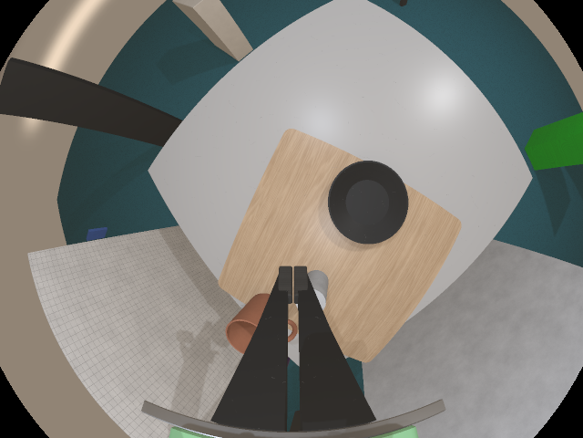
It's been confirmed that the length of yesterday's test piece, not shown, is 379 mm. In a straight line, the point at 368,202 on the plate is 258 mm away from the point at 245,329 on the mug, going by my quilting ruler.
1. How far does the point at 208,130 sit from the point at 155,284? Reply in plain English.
Straight line: 418 mm.
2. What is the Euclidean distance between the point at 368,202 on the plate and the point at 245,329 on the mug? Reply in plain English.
The stated value is 258 mm.
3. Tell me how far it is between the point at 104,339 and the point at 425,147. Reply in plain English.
Straight line: 660 mm.
